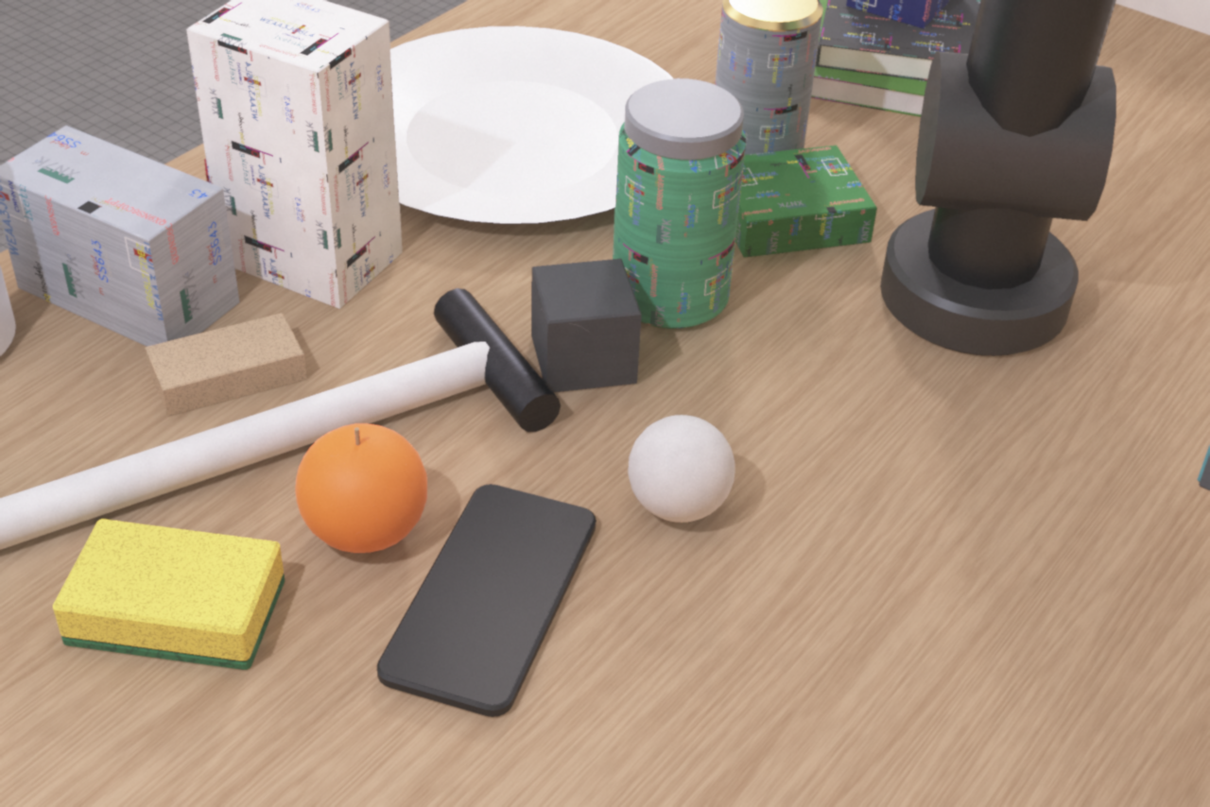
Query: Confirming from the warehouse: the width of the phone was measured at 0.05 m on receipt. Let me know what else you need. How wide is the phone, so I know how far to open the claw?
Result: 0.05 m
